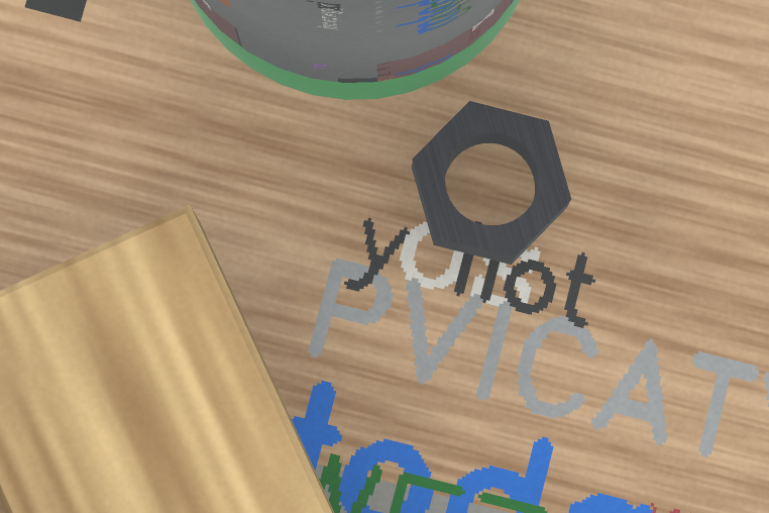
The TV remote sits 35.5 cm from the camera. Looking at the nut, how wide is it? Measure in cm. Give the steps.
Distance ≈ 37.4 cm
Opposite edges: (432, 240), (549, 123)
Apparent size = √((549 - 432)² + (240 - 123)²) = 165 px
Focal length ≈ 2760 px
Real size = distance · apparent size / focal length = 37.4 · 165 / 2760 = 2.2 cm
